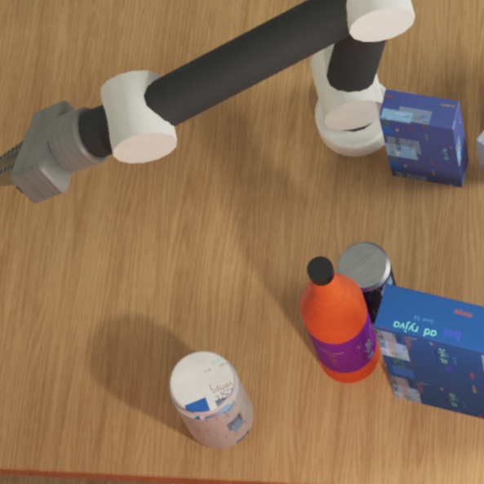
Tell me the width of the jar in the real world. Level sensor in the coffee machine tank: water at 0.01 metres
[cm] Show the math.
Distance from the camera ≈ 276.9 cm
Edges: (180, 415), (241, 384)
Span in pixels = √((241 − 180)² + (415 − 384)²) = 68 px
Focal length ≈ 2320 px
Actual span = distance from the camera × span in pixels / focal length = 276.9 × 68 / 2320 = 8.1 cm
